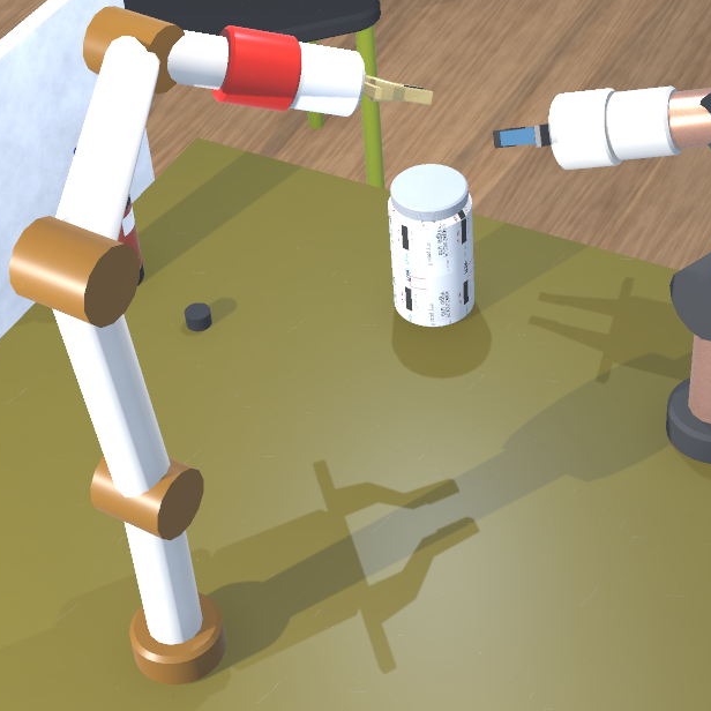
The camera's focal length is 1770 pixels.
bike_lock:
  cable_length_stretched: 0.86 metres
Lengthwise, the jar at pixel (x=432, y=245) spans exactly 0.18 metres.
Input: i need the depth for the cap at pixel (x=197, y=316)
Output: About 1.96 metres
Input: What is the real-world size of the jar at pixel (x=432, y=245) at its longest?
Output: 0.18 metres
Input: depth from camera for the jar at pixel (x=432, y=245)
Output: About 1.87 metres
